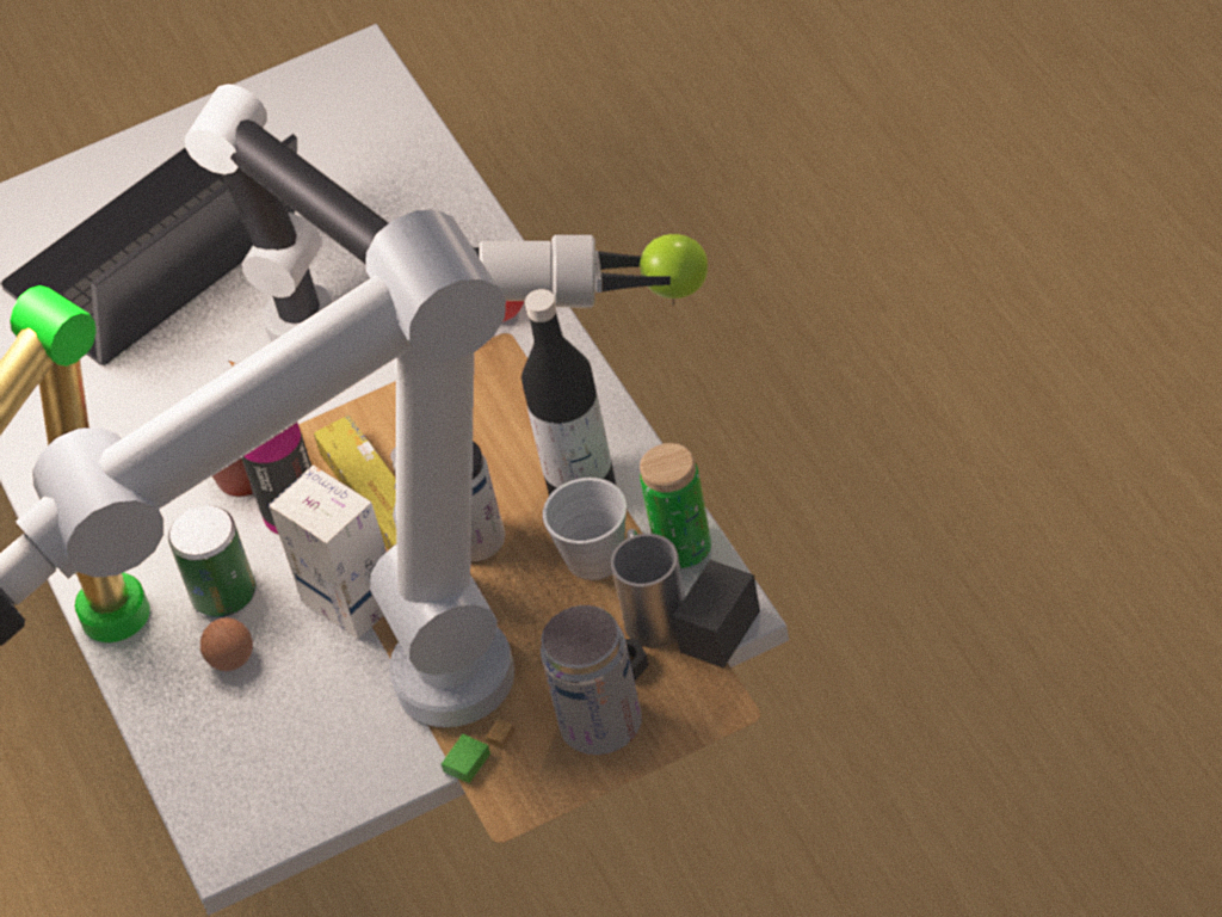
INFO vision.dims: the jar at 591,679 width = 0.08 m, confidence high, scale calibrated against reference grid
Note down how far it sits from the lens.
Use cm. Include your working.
Actual span = 8.0 cm (your figure)
Edges: (550, 689), (630, 669)
Span in the image = √((630 − 550)² + (689 − 669)²) = 82 px
Focal length ≈ 3320 px
Distance = focal length × actual span ÷ span in the image = 3320 × 8.0 ÷ 82 = 323.9 cm
